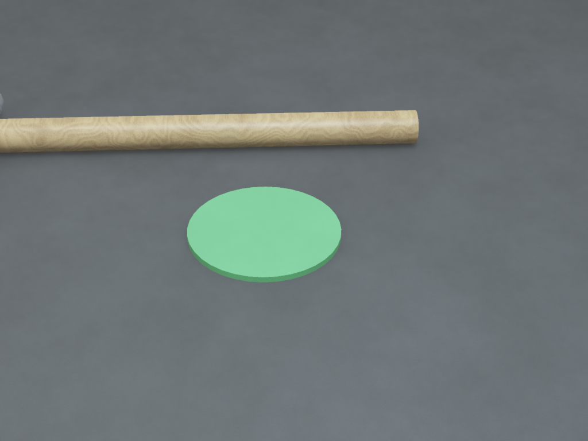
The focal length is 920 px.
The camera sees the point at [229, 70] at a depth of 0.793 m.
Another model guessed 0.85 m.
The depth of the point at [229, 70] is 0.793 m.
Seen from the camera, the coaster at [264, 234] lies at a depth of 0.591 m.
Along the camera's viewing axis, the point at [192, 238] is 0.587 m out.
